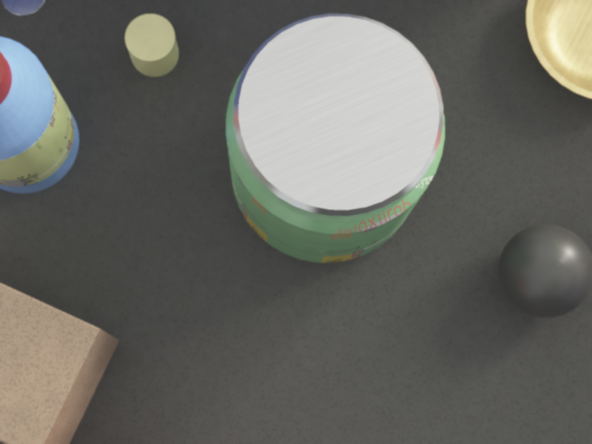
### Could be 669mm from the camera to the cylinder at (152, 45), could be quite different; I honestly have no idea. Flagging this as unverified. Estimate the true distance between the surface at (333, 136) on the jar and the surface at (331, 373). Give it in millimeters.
133mm

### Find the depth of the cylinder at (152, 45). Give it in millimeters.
495mm

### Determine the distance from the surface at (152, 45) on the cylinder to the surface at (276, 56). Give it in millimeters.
103mm

